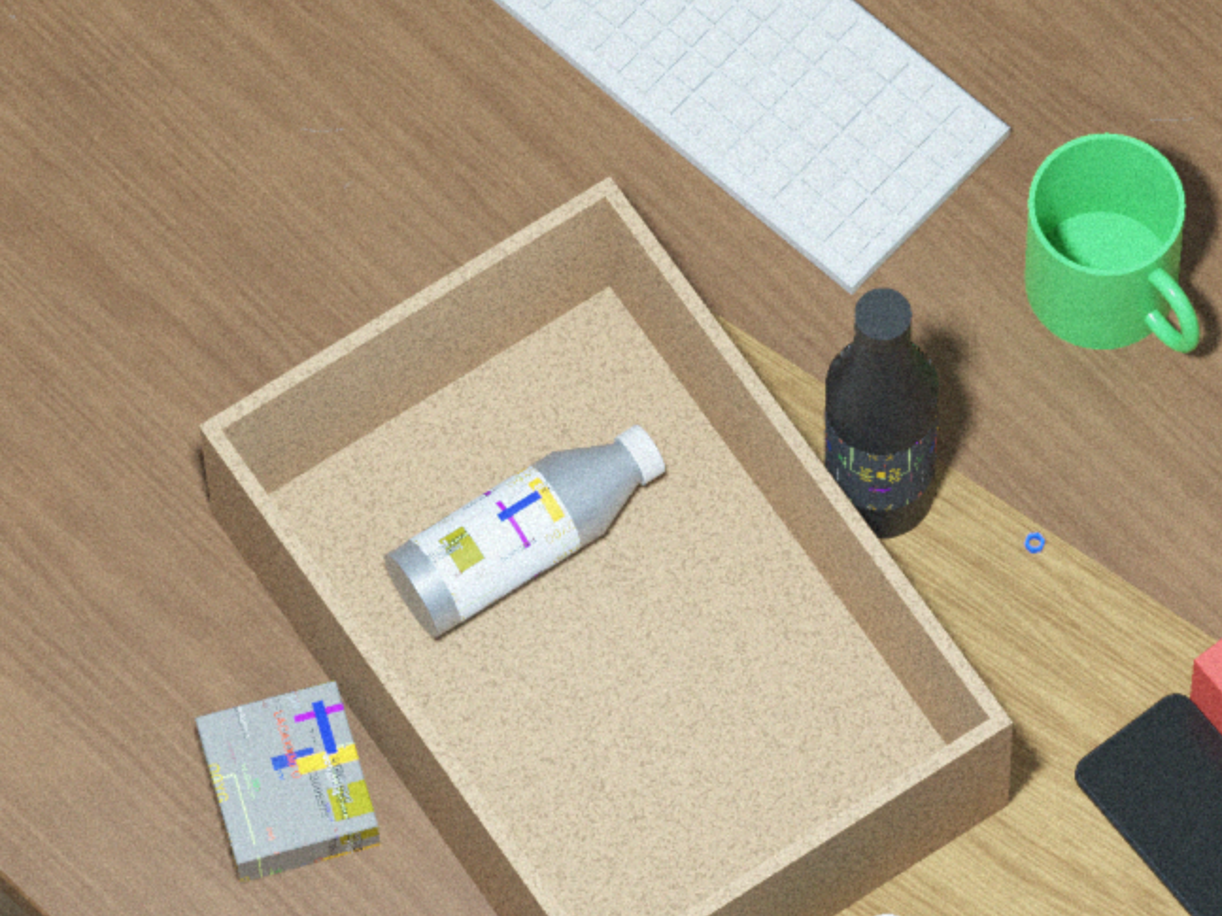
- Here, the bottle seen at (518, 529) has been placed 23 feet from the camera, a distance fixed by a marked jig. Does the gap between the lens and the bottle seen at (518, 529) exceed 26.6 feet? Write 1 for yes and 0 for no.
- 0
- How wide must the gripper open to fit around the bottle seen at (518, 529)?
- 0.2 feet
